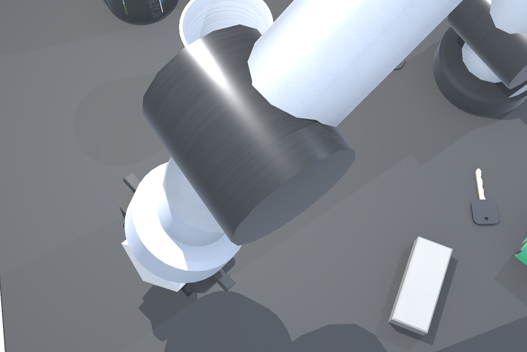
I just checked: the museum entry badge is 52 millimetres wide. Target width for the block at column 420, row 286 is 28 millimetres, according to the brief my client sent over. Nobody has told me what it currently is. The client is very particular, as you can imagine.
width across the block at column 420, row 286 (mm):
37
